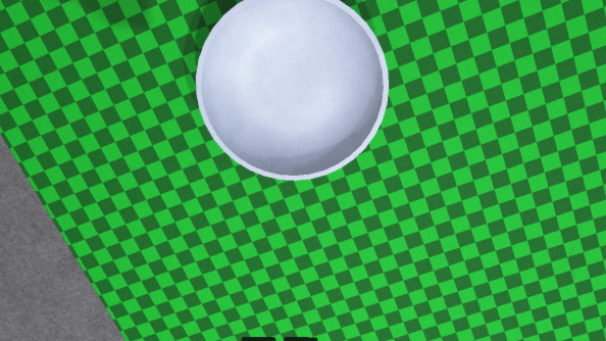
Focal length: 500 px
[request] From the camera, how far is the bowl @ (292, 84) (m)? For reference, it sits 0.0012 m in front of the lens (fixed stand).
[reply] Roughly 0.3 m. The 0.0012 m figure must have the wrong number or unit.
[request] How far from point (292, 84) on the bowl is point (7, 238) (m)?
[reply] 1.126 m
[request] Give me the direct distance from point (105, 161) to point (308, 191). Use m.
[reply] 0.133 m
